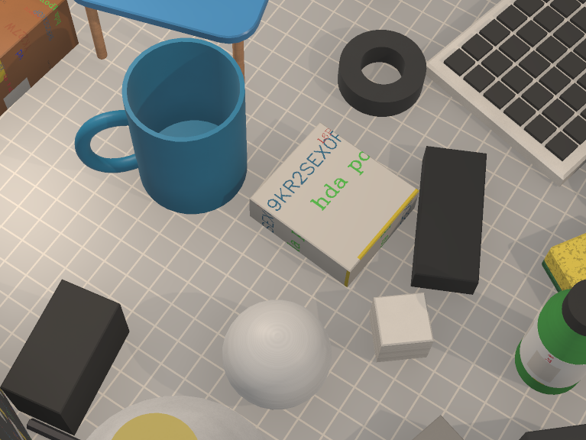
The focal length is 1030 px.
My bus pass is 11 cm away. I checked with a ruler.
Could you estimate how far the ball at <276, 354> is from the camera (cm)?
59.4 cm
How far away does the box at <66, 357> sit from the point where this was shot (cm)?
60.5 cm
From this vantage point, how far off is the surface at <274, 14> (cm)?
78 cm
